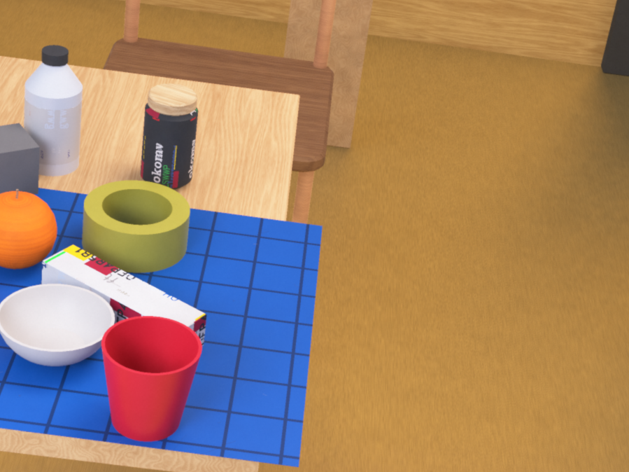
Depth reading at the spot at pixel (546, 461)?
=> Approx. 8.8 ft.
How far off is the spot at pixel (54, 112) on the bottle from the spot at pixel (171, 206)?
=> Approx. 0.6 ft.
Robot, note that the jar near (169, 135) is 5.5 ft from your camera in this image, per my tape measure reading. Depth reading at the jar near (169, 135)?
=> 5.5 ft.
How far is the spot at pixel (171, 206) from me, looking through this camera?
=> Approx. 5.2 ft.
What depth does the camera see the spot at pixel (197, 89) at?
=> Approx. 6.4 ft.
